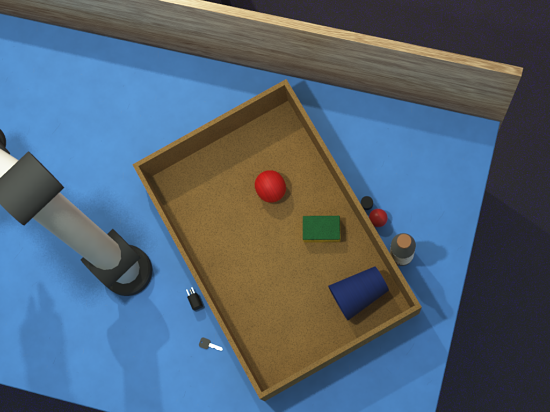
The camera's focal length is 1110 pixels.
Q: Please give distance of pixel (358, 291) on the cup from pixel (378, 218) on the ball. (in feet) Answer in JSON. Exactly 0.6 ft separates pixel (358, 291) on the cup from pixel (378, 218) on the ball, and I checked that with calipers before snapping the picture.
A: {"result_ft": 0.6}
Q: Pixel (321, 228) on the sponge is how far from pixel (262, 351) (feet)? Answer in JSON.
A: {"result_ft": 1}
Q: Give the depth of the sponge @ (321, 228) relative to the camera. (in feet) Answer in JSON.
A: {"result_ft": 8.2}
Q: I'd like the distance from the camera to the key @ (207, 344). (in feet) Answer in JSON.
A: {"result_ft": 8.2}
